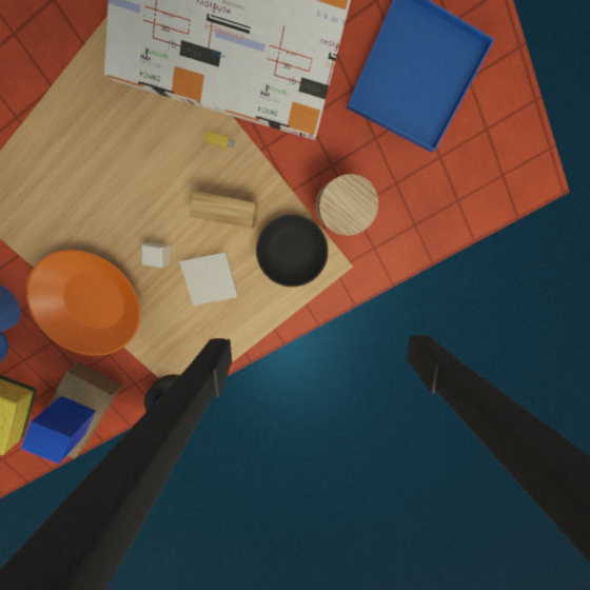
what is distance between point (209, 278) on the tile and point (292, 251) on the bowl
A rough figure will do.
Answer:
Approximately 12 centimeters.
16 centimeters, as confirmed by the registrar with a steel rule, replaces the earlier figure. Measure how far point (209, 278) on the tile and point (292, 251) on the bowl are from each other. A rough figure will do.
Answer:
16 centimeters.
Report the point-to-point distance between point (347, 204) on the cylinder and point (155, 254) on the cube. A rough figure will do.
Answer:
Approximately 33 centimeters.
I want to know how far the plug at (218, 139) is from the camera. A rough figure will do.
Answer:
Approximately 46 centimeters.
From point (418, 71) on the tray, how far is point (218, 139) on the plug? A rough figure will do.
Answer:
Approximately 32 centimeters.
